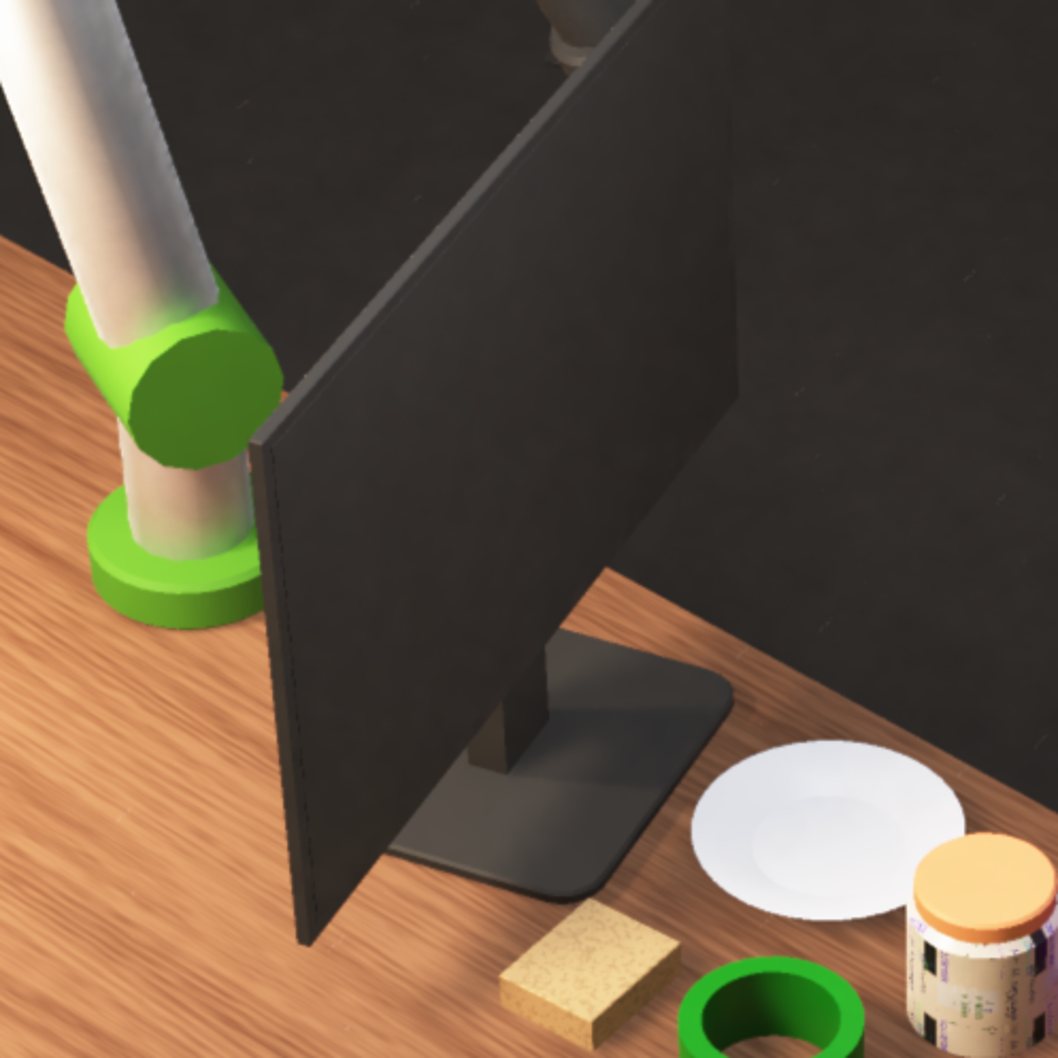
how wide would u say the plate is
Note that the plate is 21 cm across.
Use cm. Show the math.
Real size ≈ 21.0 cm (as stated)
Answer: 21.0 cm
